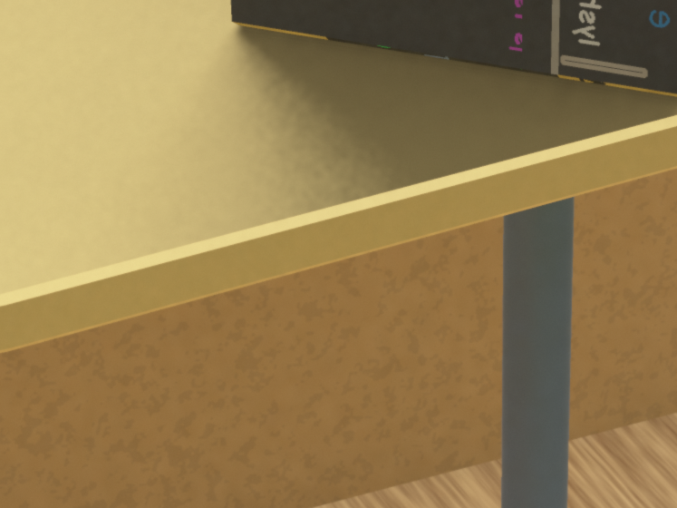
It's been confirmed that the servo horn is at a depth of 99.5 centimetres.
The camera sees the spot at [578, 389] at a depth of 68.4 centimetres.
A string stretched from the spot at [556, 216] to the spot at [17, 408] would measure 20.7 centimetres.
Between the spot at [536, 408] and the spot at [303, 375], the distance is 18.4 centimetres.
